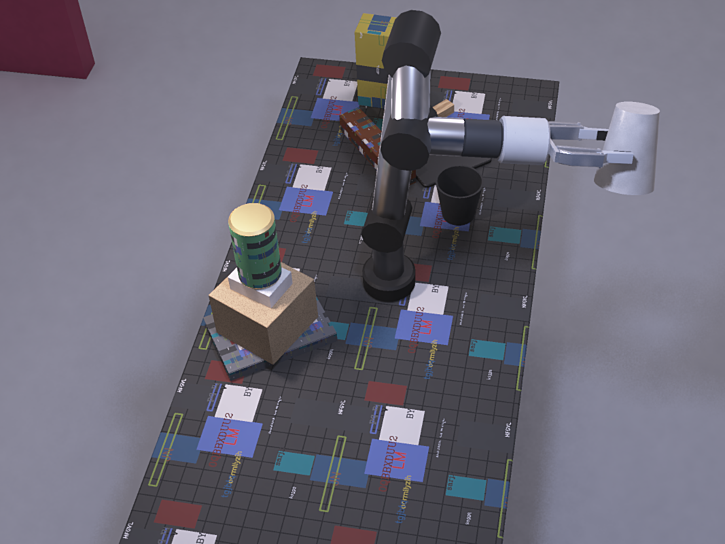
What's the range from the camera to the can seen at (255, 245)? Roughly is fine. Around 1.6 m.
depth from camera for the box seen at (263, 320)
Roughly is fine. Looks like 1.7 m.
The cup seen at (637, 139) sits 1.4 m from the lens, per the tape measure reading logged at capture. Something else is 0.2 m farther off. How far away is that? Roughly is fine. It works out to 1.6 m.
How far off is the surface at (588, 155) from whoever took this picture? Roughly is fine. It's 1.4 m away.
